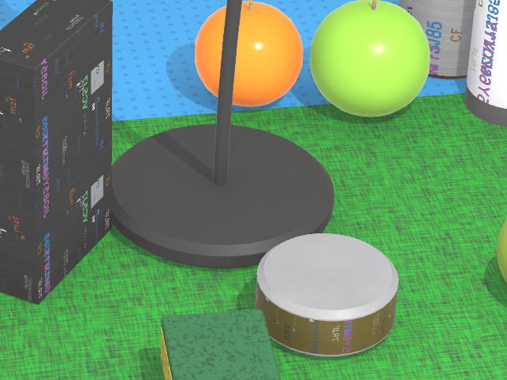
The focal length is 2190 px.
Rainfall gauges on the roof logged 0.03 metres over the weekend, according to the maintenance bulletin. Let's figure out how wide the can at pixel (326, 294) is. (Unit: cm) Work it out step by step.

Distance from the camera ≈ 129.6 cm
Endpoints: (256, 288), (396, 301)
Apparent size = √((396 - 256)² + (301 - 288)²) = 141 px
True size = distance from the camera × apparent size / focal length = 129.6 × 141 / 2190 = 8.3 cm
